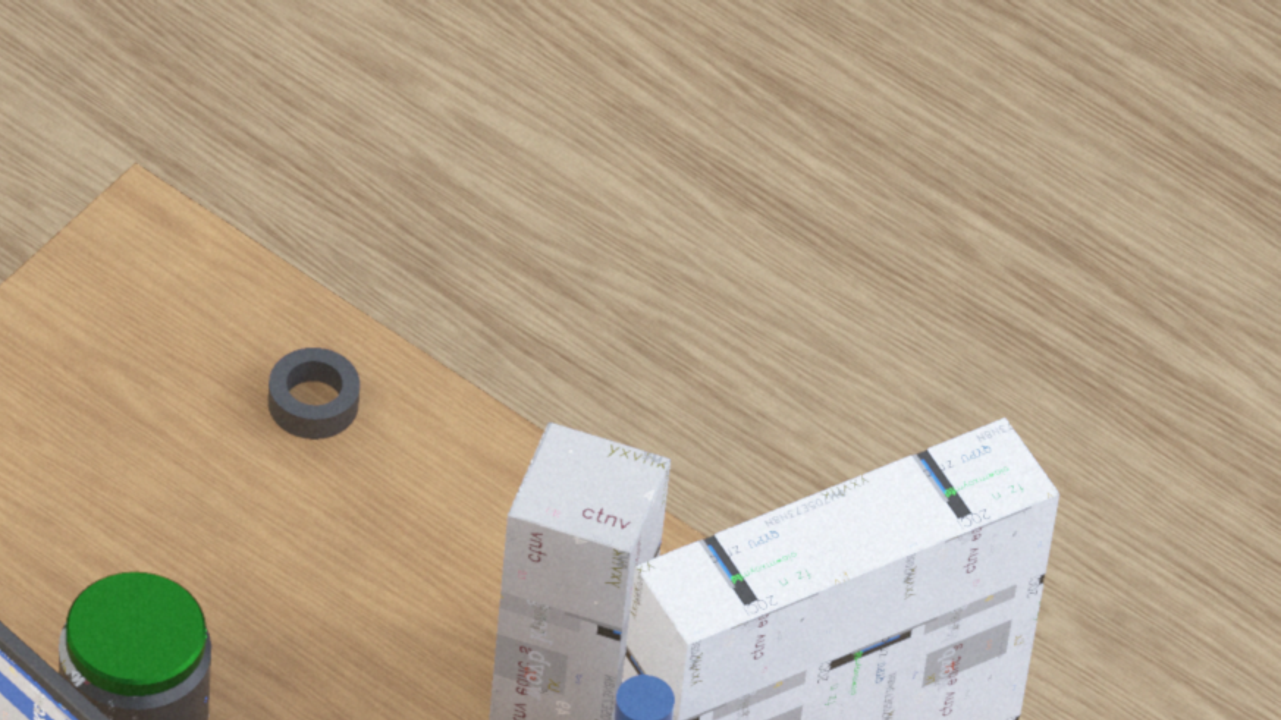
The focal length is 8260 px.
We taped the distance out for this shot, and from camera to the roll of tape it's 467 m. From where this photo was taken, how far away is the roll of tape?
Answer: Roughly 467 centimetres. The 467 m figure must have the wrong number or unit.
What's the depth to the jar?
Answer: 443 centimetres.
